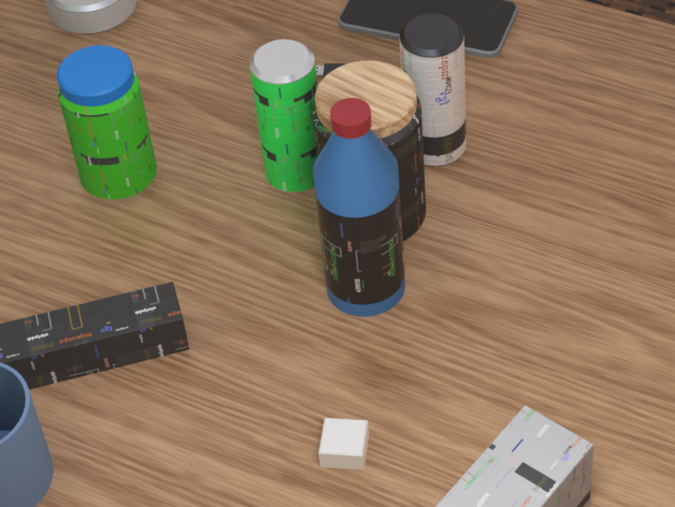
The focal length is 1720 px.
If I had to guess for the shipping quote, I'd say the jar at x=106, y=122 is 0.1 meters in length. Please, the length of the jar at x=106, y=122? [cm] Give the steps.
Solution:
Distance ≈ 144.5 cm
Edges: (88, 46), (125, 197)
Span in pixels = √((125 − 88)² + (197 − 46)²) = 155 px
Real span = distance × span in pixels / focal length = 144.5 × 155 / 1720 = 13.0 cm
